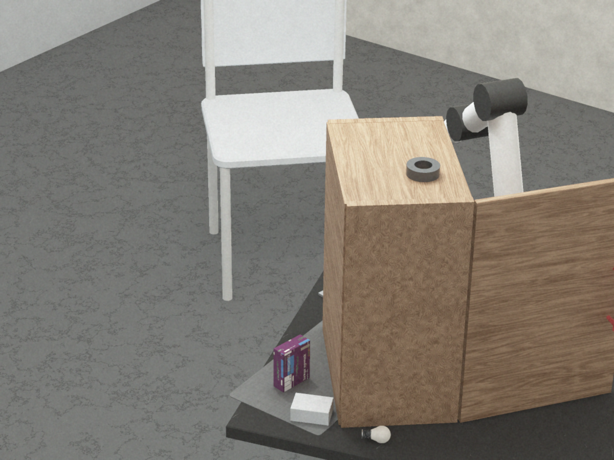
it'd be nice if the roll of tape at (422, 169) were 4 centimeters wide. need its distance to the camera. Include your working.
Physical size ≈ 5.8 cm
Endpoints: (406, 168), (439, 170)
Apparent size = √((439 − 406)² + (170 − 168)²) = 33 px
Focal length ≈ 1490 px
Distance = focal length × physical size ÷ apparent size = 1490 × 5.8 ÷ 33 = 261.9 cm
